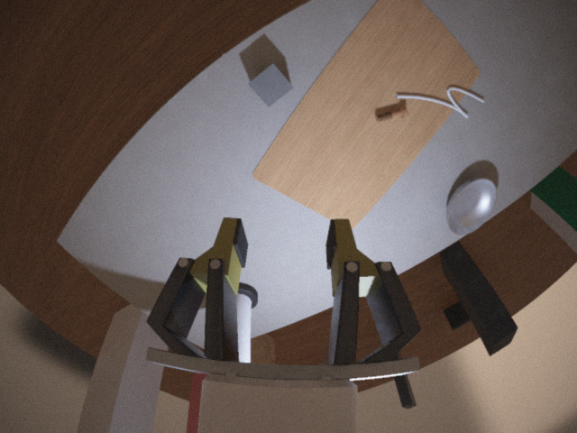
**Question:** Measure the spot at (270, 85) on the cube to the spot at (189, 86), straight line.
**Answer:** 0.128 metres

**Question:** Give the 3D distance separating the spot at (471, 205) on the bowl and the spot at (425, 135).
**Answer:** 0.227 metres

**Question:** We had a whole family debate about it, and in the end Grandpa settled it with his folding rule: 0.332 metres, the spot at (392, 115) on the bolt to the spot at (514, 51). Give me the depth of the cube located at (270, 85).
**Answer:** 0.299 metres

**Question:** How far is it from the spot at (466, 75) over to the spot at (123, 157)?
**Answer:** 0.619 metres

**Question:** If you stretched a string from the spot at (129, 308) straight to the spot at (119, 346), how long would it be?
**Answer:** 0.432 metres

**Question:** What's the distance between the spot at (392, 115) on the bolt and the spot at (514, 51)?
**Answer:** 0.332 metres

